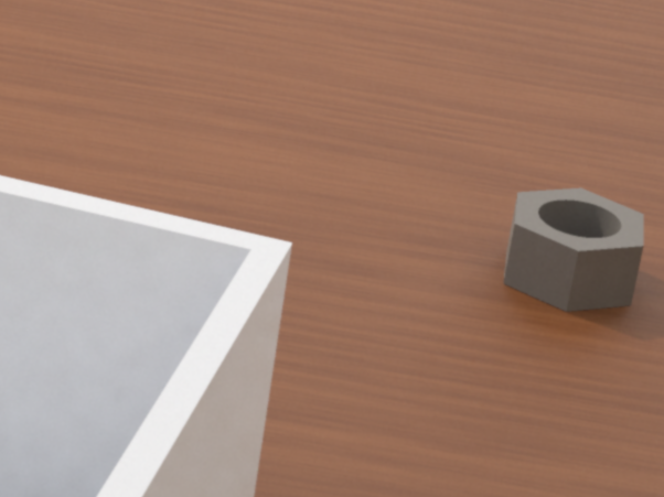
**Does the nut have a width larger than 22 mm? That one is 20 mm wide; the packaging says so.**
no

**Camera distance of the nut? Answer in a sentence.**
The camera is separated from the nut by 383 mm.

